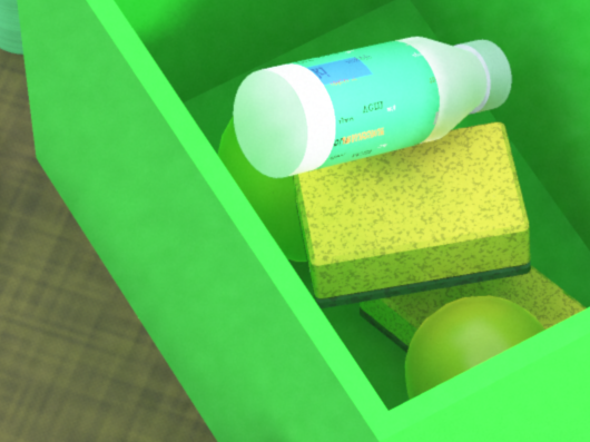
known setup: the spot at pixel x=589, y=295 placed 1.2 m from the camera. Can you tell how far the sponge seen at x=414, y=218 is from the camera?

1.13 m

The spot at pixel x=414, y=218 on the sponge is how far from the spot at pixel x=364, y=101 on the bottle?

0.05 m

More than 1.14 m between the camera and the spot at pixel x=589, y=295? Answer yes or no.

yes

